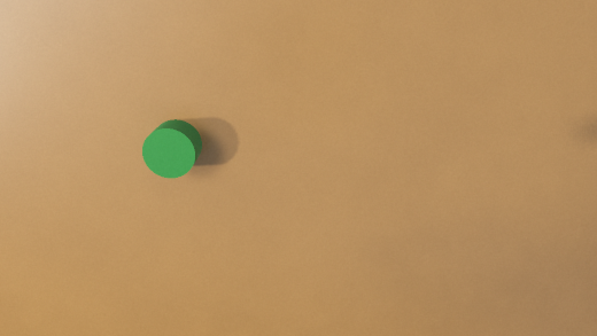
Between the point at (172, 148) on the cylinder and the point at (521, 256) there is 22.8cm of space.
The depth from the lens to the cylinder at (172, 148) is 26.9cm.
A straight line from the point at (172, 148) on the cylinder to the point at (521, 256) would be 22.8cm long.
